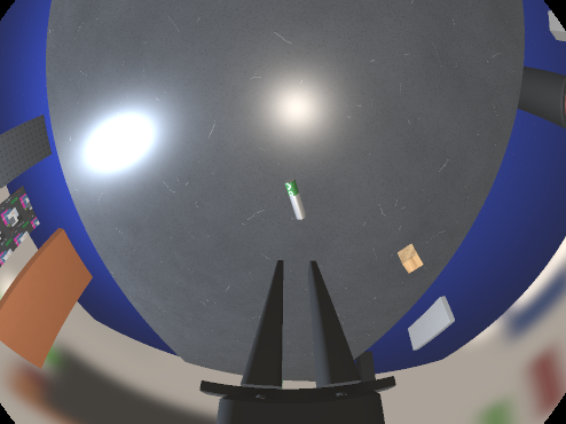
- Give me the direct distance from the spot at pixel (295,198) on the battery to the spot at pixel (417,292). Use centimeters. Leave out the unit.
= 29.8
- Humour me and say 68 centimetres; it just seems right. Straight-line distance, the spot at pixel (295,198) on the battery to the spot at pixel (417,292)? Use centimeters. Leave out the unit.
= 29.8
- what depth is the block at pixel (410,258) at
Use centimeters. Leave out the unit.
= 23
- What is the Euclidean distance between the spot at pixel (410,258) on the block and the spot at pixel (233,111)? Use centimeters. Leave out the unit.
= 26.1
